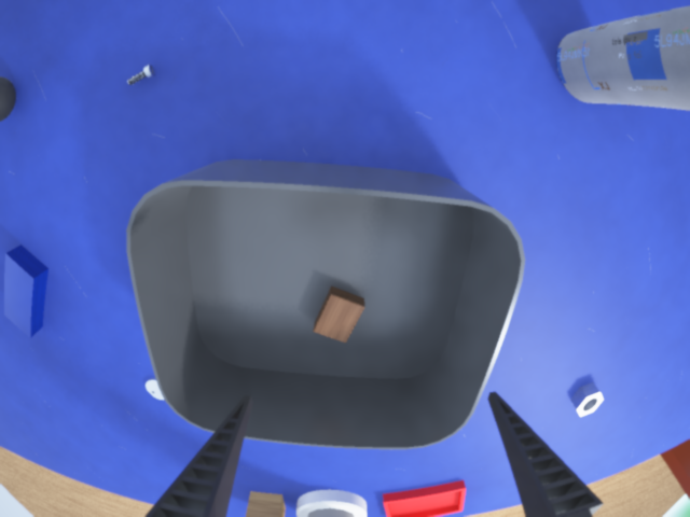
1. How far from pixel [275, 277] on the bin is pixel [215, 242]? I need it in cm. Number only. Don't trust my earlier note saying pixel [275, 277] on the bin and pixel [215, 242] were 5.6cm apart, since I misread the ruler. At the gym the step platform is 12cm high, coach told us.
5
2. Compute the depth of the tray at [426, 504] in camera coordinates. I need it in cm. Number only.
37.4
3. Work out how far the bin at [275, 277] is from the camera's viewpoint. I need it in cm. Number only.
24.4
